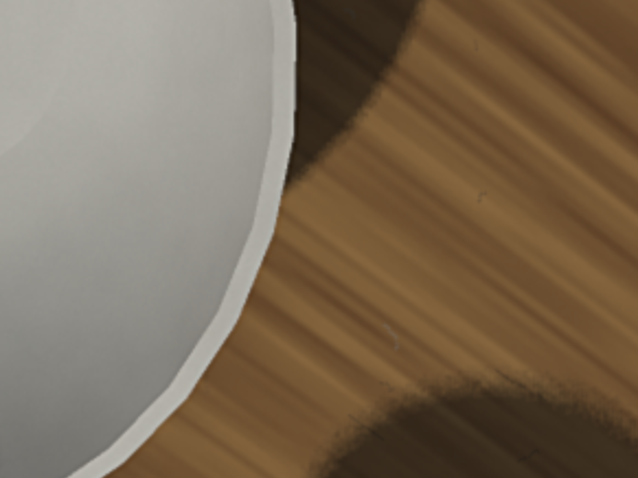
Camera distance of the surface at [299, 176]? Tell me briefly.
About 0.23 m from the camera.
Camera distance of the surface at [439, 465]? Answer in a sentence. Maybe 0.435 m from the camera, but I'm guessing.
That's 0.243 m.
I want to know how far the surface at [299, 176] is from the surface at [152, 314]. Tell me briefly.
Estimated: 0.041 m.
